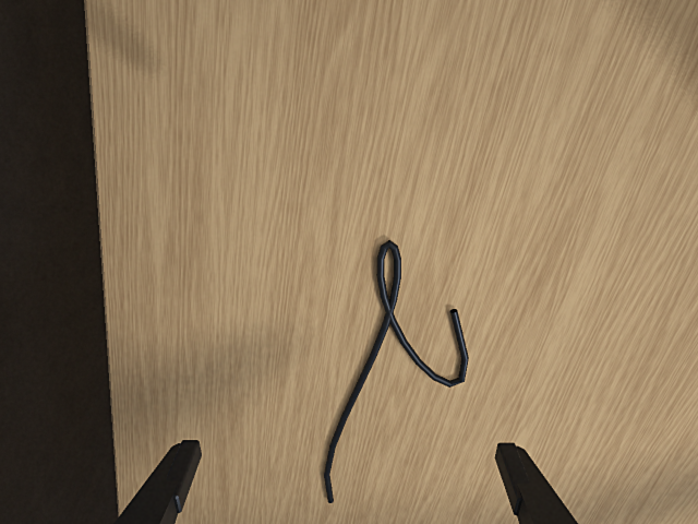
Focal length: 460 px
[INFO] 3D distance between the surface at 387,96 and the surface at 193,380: 202 mm.
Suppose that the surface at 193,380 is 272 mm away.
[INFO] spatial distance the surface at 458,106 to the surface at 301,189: 82 mm.
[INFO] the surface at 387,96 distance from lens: 204 mm.
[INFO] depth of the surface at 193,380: 272 mm.
